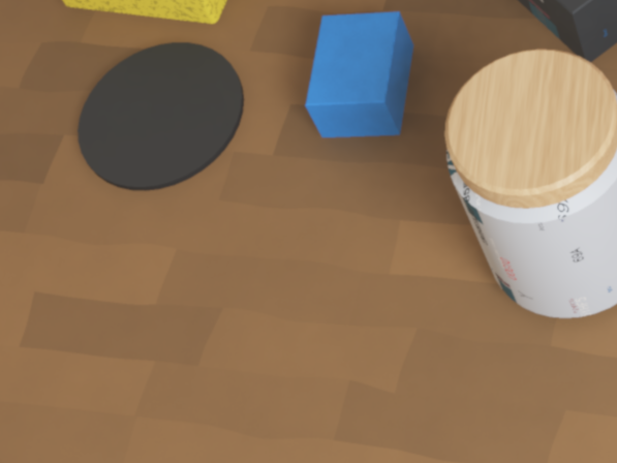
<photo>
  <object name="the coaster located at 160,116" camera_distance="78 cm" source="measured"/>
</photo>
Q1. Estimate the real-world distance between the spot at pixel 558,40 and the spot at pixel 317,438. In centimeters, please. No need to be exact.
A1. 20

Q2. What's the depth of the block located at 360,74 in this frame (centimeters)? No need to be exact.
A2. 73

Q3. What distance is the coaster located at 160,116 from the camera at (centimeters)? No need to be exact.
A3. 78

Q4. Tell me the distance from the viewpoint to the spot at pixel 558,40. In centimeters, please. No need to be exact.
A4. 74

